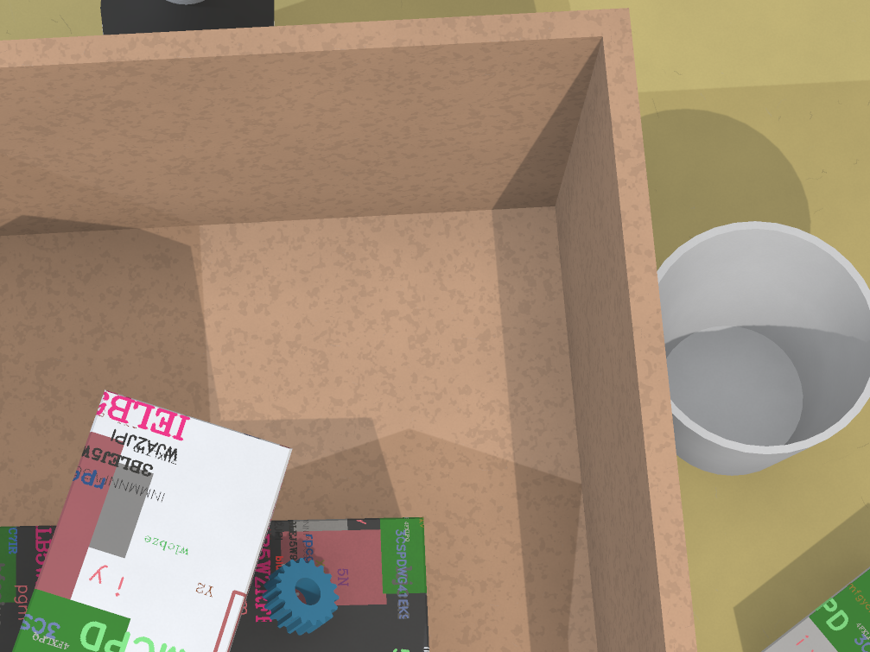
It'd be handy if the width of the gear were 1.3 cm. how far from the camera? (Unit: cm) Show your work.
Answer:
Physical size ≈ 2.8 cm
Edge pixels: (270, 618), (330, 575)
Size in the image = √((330 − 270)² + (618 − 575)²) = 74 px
Focal length ≈ 2980 px
Distance from the camera = focal length × physical size / size in the image = 2980 × 2.8 / 74 = 112.8 cm
